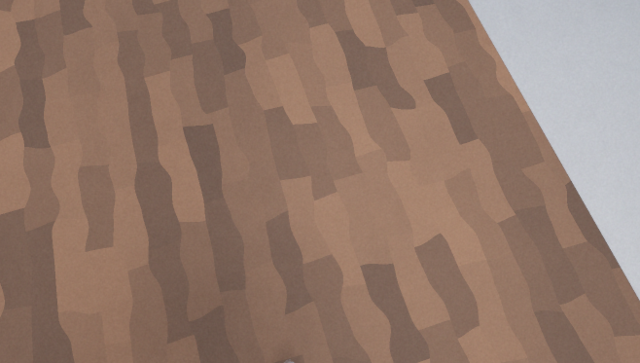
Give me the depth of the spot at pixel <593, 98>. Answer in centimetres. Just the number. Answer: 128.3
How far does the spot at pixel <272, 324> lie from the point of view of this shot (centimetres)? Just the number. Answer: 18.9
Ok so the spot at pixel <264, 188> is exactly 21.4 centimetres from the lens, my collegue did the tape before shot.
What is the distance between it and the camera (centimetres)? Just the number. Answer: 21.4
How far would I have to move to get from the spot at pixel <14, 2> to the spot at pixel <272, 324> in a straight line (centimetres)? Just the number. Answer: 21.1
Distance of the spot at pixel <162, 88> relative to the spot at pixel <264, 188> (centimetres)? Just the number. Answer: 7.1
